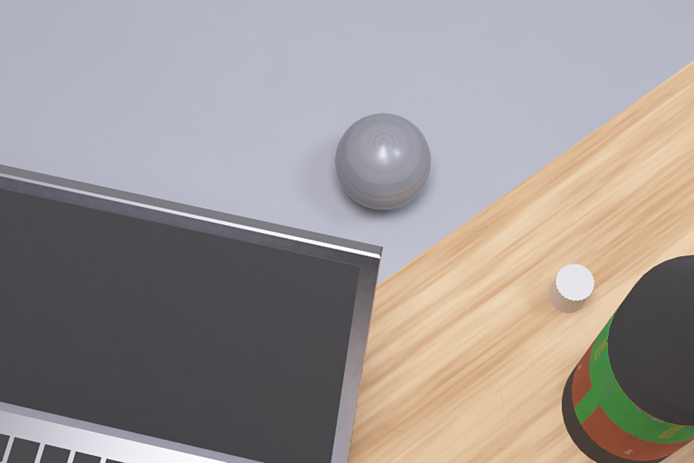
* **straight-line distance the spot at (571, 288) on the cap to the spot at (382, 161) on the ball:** 5.4 inches.
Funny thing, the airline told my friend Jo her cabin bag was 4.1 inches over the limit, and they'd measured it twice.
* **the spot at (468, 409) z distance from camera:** 30.5 inches.
